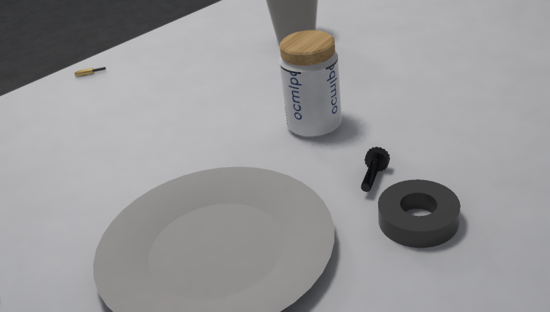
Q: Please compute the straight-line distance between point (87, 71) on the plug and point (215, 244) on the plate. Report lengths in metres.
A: 0.438 m
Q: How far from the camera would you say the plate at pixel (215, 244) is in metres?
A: 0.547 m
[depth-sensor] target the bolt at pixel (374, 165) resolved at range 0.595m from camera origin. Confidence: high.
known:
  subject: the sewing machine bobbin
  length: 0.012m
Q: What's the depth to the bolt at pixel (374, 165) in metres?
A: 0.595 m
